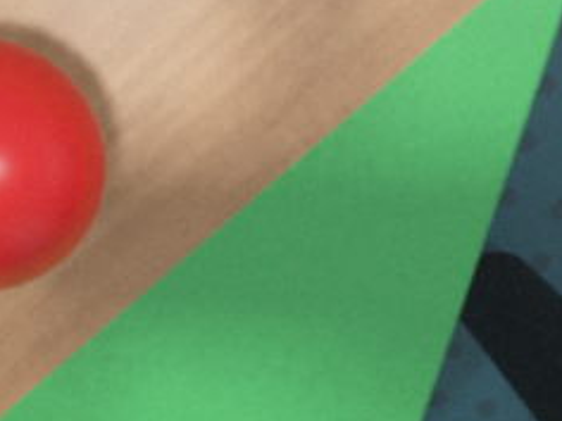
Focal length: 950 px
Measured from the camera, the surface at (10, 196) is 8.5 inches away.
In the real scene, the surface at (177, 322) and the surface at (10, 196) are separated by 3.8 inches, point to point.
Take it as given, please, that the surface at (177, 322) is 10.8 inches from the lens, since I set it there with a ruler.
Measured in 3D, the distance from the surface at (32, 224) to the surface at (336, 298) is 4.1 inches.
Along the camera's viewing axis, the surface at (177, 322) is 10.8 inches out.
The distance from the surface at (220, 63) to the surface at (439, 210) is 2.9 inches.
